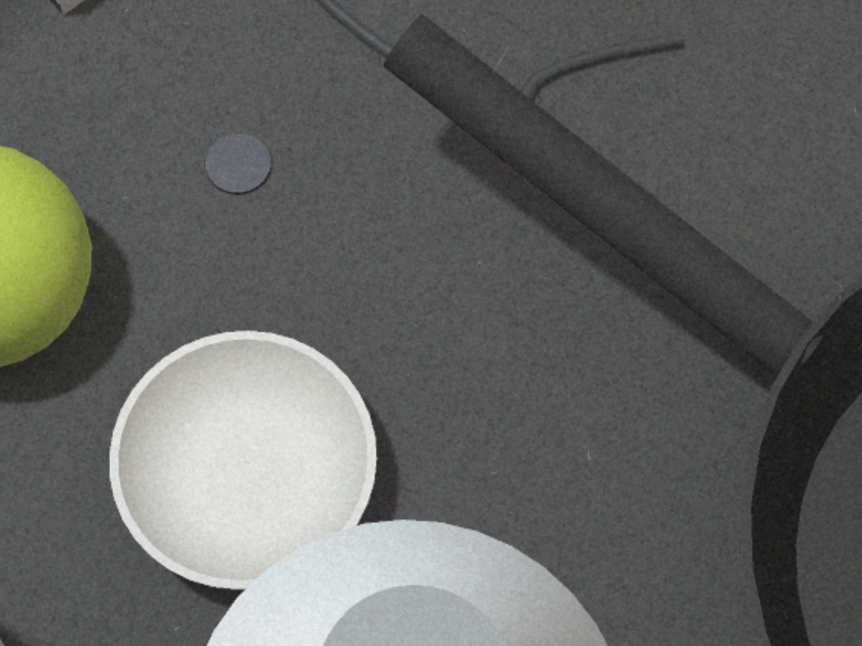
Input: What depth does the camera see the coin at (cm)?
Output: 61.6
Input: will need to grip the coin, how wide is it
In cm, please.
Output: 2.4
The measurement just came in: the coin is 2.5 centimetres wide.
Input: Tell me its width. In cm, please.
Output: 2.5
